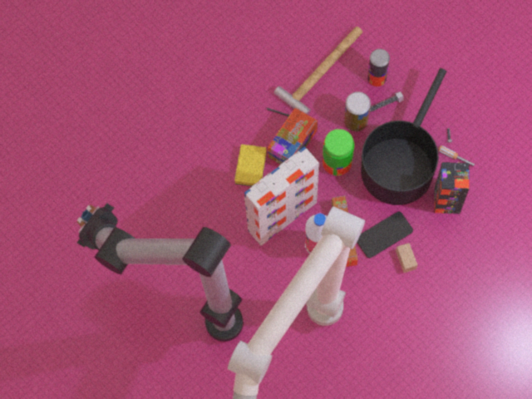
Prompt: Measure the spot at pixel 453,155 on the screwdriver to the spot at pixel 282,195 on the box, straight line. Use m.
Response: Approximately 0.55 m.

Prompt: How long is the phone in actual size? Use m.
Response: Approximately 0.15 m.

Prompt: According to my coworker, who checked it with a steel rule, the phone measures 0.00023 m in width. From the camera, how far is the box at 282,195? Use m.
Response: Approximately 3.09 m.

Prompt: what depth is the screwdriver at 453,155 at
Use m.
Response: Approximately 3.37 m.

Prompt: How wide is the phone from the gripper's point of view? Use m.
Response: I think there's been a mix-up: it looks like 0.07 m, not 0.00023 m.

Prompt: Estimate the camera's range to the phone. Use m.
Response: Approximately 3.31 m.

